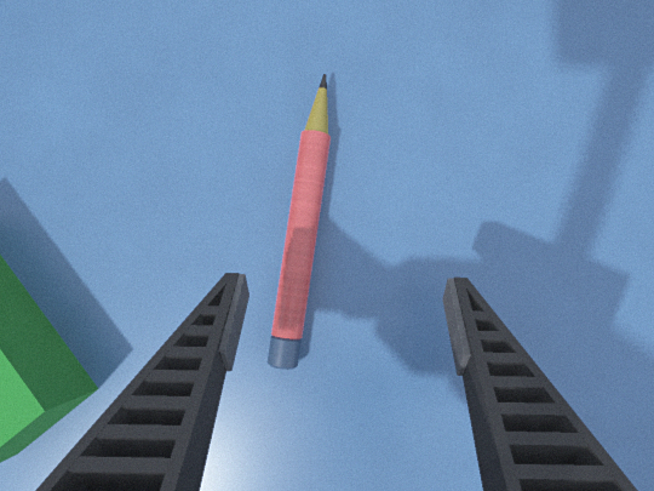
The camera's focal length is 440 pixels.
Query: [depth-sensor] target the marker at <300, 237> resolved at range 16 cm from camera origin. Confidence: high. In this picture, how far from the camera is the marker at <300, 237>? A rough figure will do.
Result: The scene depth at the marker at <300, 237> is 16 cm.
